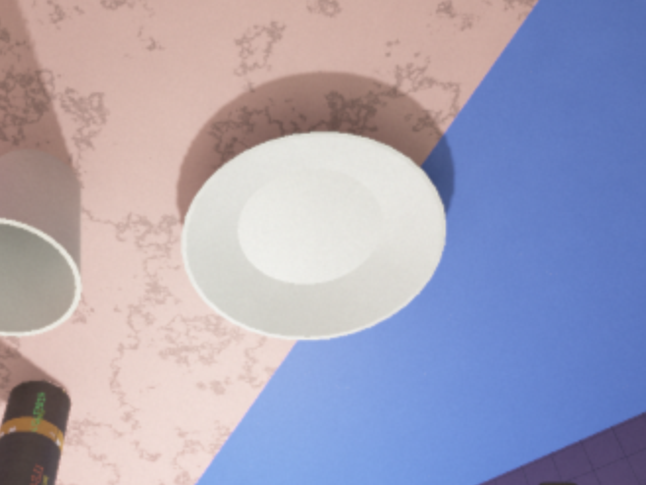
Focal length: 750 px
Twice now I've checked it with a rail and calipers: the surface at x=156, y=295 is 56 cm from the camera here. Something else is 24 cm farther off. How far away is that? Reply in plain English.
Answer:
Going by the figure you gave, it's 80 cm.
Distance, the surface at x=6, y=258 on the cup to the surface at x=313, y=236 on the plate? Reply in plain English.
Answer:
21.1 cm
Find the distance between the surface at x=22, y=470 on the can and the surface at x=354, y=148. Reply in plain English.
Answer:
It comes to 33.6 cm.
